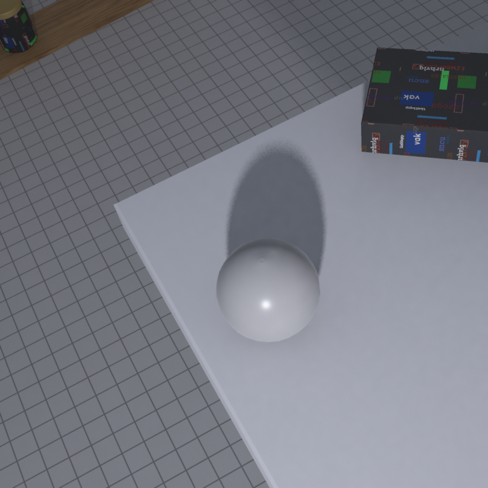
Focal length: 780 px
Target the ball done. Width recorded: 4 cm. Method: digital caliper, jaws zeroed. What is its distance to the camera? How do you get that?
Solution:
Real size ≈ 4.0 cm (as stated)
Edges: (216, 289), (319, 289)
Size in the image = 319 - 216 = 103 px
Depth = focal length × real size / size in the image = 780 × 4.0 / 103 = 30.3 cm
